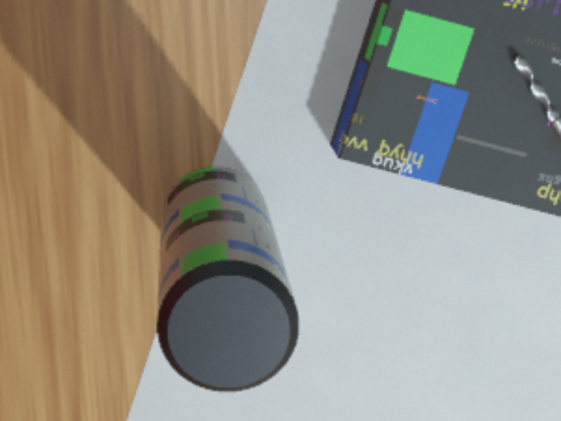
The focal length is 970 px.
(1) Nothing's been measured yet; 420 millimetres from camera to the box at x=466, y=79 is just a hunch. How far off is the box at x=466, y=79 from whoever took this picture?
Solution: The depth is 449 millimetres.
